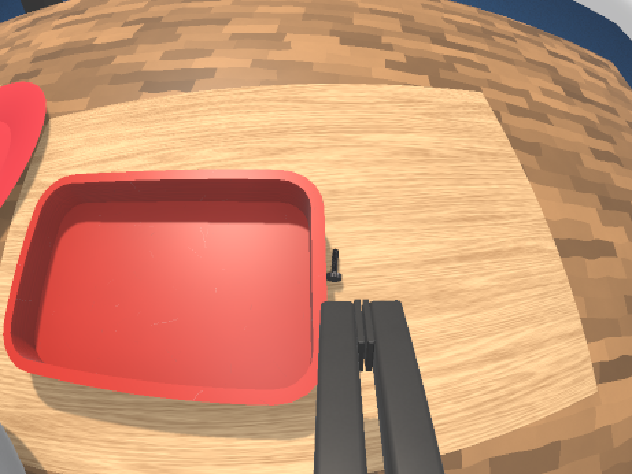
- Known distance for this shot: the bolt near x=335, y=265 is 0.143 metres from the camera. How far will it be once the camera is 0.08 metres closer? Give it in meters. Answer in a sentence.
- Going by the figure you gave, it's 0.063 metres.
